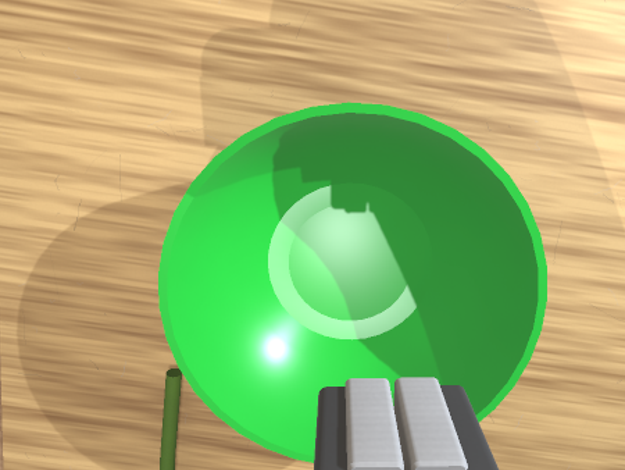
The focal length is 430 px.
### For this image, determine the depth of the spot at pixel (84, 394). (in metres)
0.215 meters.

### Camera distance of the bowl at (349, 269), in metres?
0.186 meters.

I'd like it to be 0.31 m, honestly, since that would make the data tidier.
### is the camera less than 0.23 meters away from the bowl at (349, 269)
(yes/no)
Yes.

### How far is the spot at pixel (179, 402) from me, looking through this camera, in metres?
0.214 meters.

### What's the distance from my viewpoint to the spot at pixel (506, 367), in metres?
0.154 meters.

